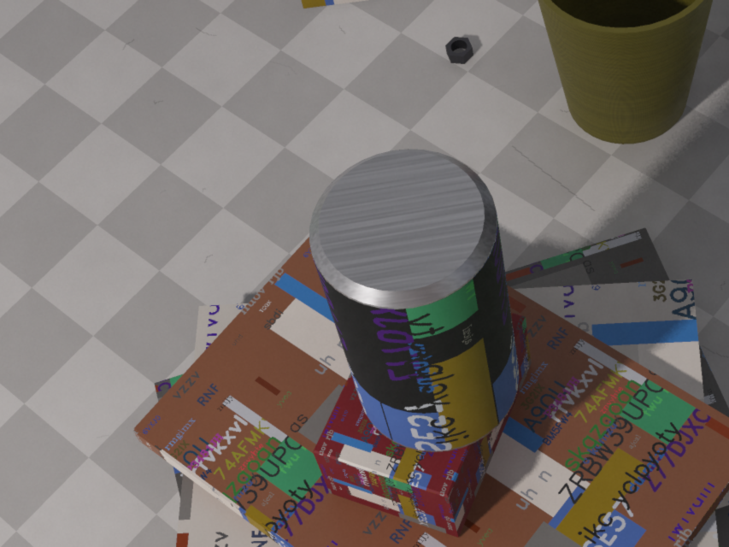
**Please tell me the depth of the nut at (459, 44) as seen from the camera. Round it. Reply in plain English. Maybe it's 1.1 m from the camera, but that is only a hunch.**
I'd estimate 0.84 m.

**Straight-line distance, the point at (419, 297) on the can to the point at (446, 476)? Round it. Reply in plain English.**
Just about 0.12 m.

